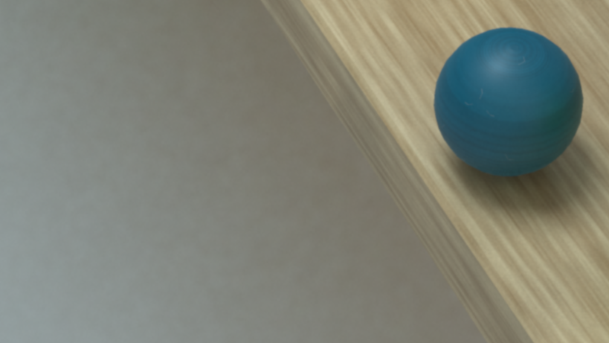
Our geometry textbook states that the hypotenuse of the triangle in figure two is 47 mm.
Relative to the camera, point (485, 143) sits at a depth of 574 mm.
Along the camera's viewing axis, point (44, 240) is 1400 mm out.
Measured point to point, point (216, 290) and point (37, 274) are 122 mm apart.
